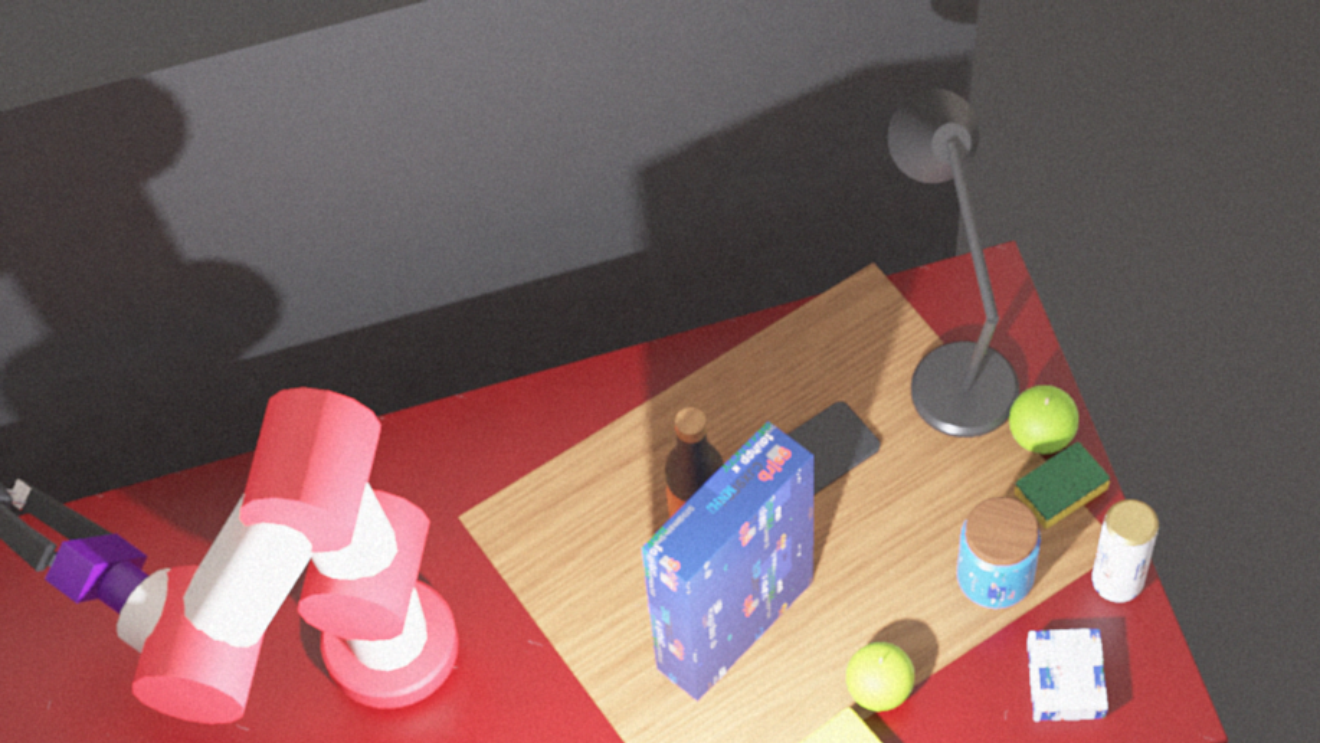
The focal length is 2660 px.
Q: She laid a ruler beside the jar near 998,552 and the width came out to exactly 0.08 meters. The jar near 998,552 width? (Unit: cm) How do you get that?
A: Real span = 8.0 cm (your figure)
There's nothing to calculate: the width is 8.0 cm.
